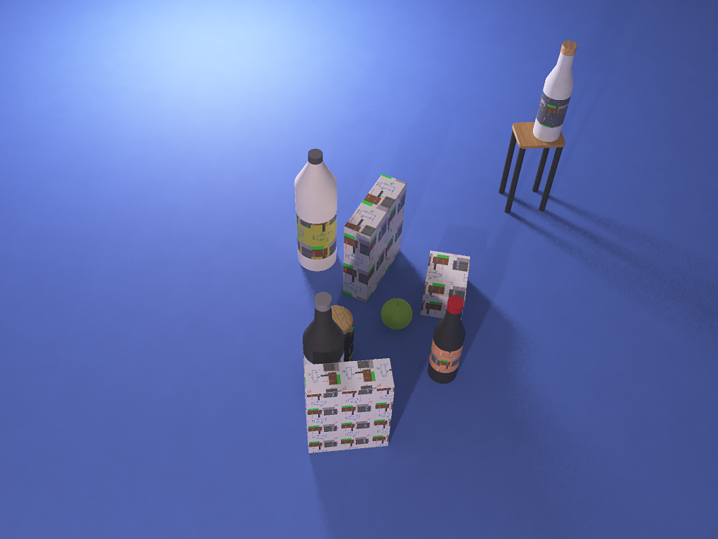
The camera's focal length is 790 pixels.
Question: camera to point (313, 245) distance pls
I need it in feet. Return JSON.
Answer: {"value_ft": 5.6}

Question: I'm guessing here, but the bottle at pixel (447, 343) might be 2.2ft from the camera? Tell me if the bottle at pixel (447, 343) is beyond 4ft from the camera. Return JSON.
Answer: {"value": true}

